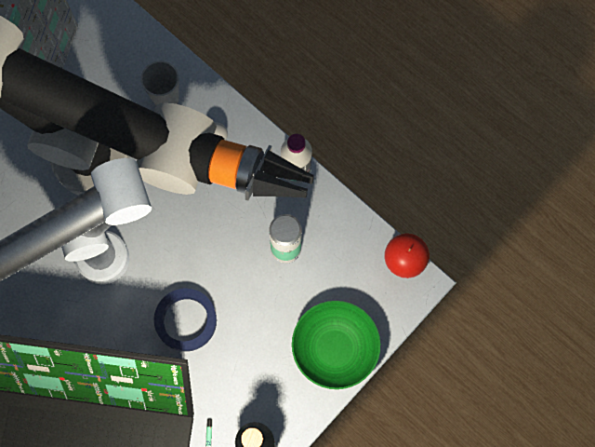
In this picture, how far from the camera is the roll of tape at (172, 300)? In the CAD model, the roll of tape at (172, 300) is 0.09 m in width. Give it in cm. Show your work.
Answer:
Actual span ≈ 9.0 cm (your figure)
Edges: (163, 342), (207, 298)
Span in pixels = √((207 − 163)² + (342 − 298)²) = 62 px
Focal length ≈ 980 px
Depth = focal length × actual span ÷ span in pixels = 980 × 9.0 ÷ 62 = 142.3 cm
